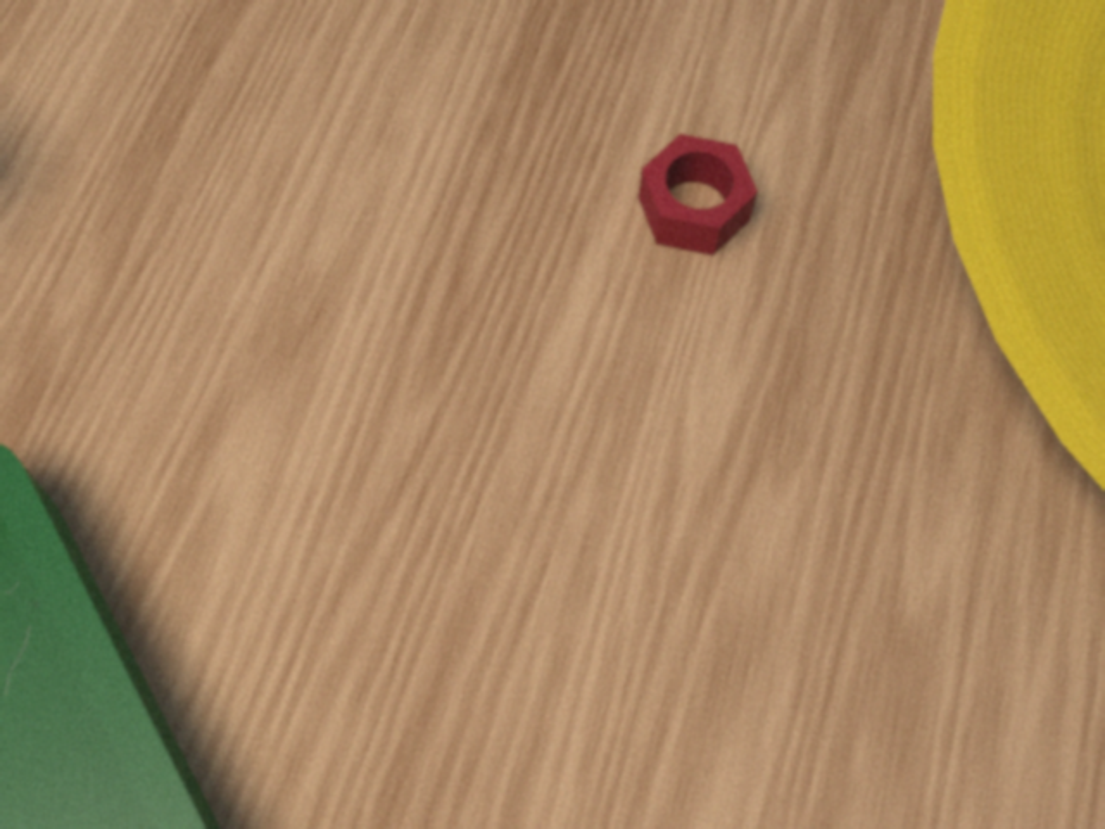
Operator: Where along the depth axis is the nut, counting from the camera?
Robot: Approximately 266 millimeters.
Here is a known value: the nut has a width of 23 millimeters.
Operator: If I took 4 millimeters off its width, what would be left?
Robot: 19 millimeters.
